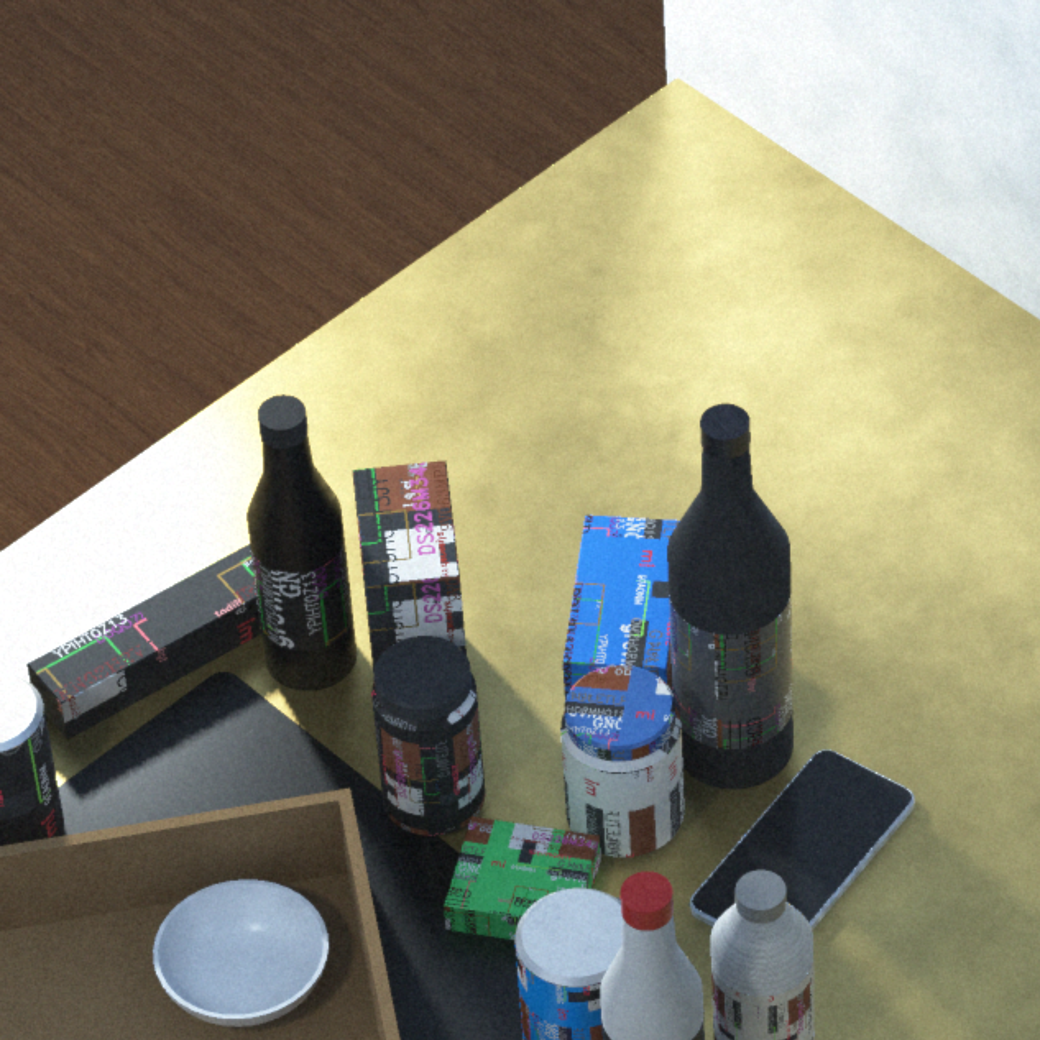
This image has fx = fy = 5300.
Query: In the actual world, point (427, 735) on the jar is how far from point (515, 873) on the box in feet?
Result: 0.3 feet.
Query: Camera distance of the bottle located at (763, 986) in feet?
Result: 10.3 feet.
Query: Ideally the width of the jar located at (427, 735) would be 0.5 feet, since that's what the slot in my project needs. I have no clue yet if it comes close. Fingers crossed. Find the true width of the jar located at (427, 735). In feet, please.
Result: 0.2 feet.
